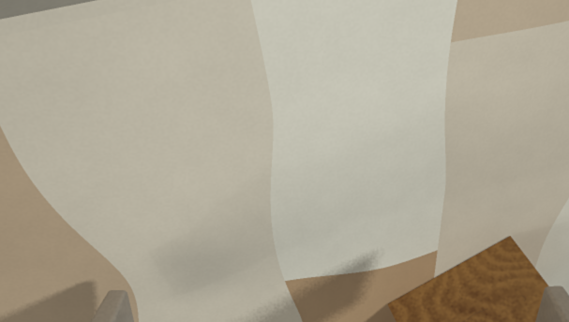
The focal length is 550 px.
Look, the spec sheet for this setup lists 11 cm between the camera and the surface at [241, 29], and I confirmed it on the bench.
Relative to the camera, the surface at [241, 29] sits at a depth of 11 cm.
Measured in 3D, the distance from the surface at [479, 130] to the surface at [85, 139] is 9.9 cm.
